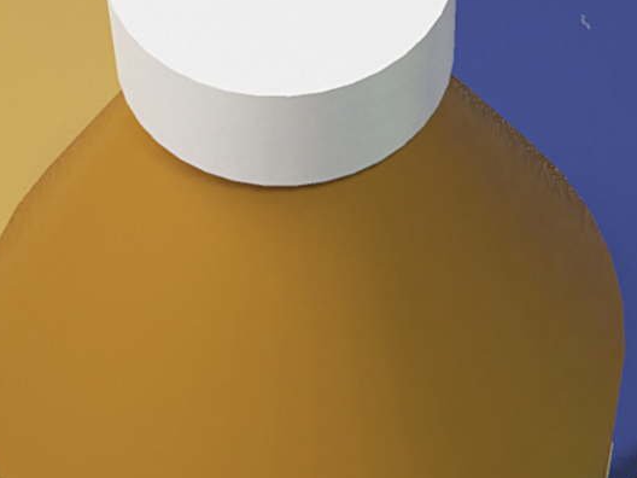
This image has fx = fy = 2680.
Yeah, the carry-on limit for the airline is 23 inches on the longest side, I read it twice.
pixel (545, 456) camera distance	10 inches
